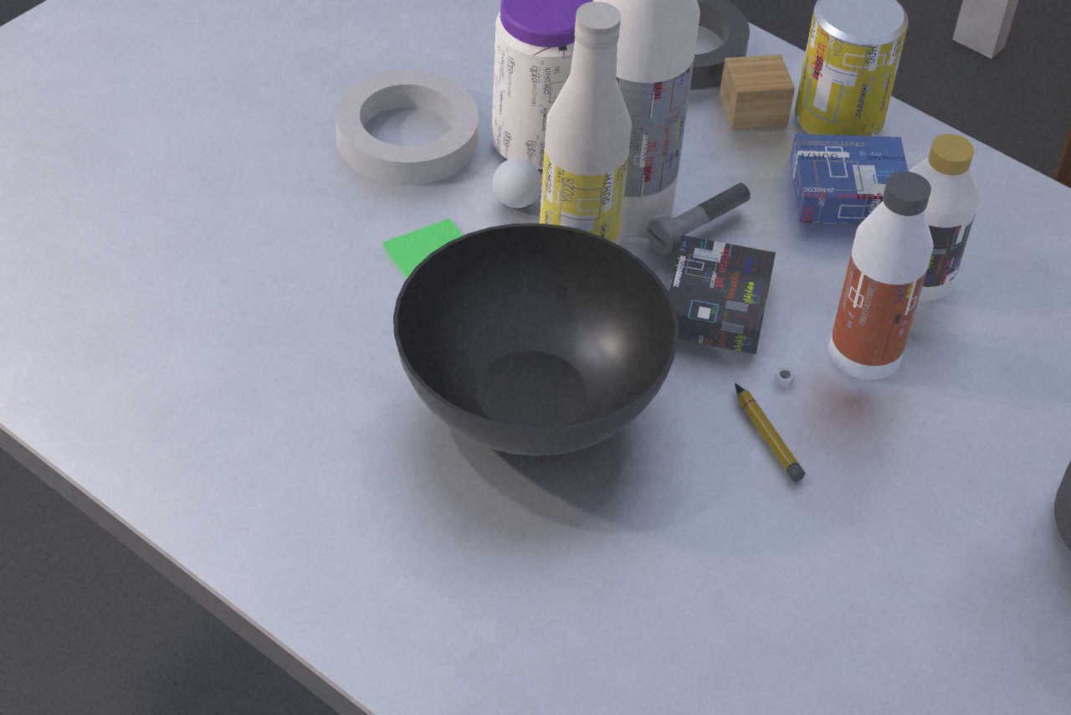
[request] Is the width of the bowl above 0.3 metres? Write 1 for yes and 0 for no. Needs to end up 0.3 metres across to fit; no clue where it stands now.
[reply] 0
